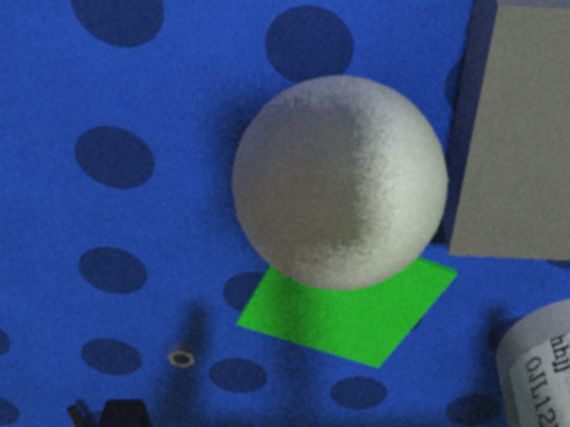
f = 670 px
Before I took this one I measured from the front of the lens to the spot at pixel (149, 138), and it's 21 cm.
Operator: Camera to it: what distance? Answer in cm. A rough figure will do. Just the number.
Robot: 21
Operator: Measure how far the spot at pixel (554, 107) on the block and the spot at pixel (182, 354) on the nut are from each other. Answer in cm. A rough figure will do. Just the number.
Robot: 17
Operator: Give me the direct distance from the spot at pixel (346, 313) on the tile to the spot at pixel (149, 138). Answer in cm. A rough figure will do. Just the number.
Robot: 10
